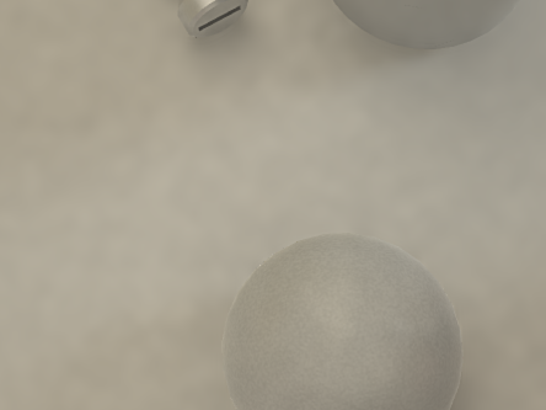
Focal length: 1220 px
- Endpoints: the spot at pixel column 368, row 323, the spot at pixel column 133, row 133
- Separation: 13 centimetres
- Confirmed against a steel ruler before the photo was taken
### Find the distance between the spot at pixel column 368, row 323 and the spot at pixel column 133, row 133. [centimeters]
13 centimetres

